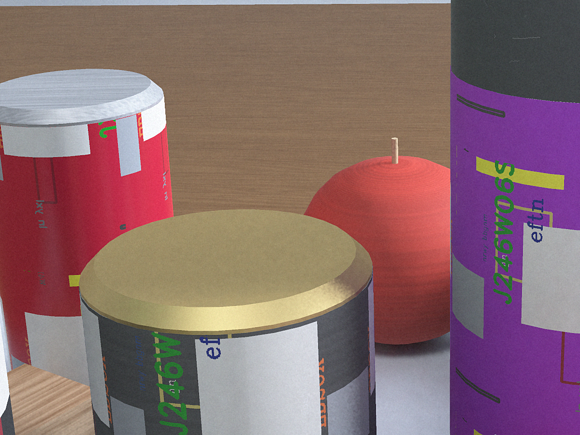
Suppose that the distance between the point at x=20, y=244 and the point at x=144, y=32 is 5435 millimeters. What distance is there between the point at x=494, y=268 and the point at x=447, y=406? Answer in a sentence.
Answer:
In the real scene, the point at x=494, y=268 and the point at x=447, y=406 are separated by 218 millimeters, point to point.
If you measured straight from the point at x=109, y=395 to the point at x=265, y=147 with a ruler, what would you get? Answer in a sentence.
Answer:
In the real scene, the point at x=109, y=395 and the point at x=265, y=147 are separated by 3616 millimeters, point to point.
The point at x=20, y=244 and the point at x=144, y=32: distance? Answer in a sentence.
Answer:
A string stretched from the point at x=20, y=244 to the point at x=144, y=32 would measure 5435 millimeters.
